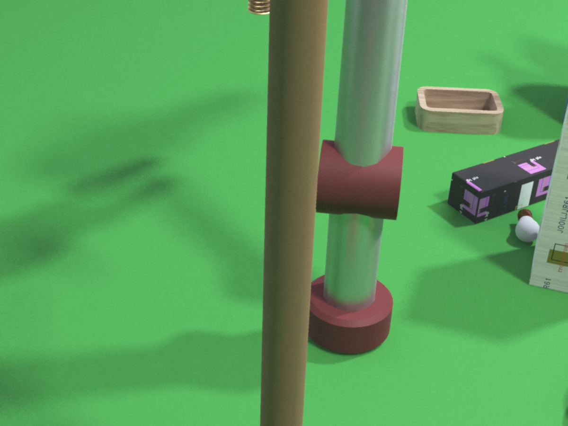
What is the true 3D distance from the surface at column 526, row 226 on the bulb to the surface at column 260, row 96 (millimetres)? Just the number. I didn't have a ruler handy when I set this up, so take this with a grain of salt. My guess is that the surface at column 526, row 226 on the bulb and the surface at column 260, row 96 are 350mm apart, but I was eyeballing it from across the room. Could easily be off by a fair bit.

401

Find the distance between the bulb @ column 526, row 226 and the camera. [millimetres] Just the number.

841

